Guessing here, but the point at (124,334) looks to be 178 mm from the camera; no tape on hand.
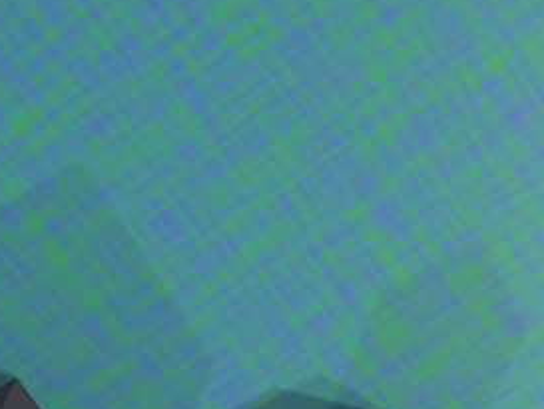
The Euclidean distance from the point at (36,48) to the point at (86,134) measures 17 mm.
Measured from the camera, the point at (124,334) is 228 mm away.
